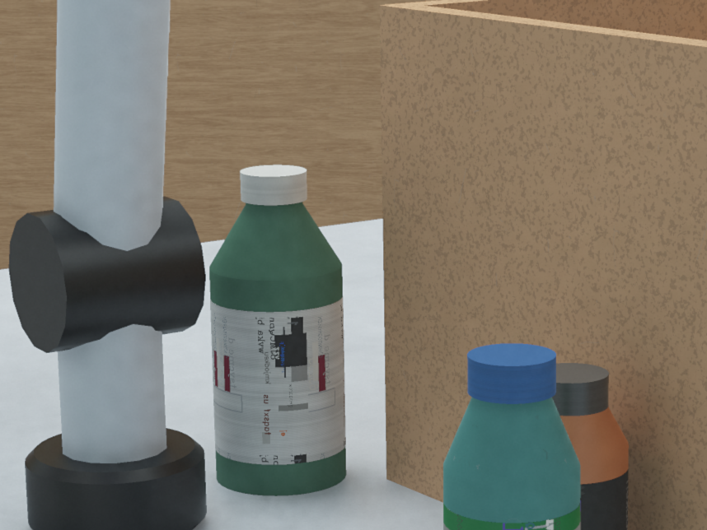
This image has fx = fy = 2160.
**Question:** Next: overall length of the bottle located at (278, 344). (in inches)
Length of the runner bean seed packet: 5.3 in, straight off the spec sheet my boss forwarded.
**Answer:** 5.9 in

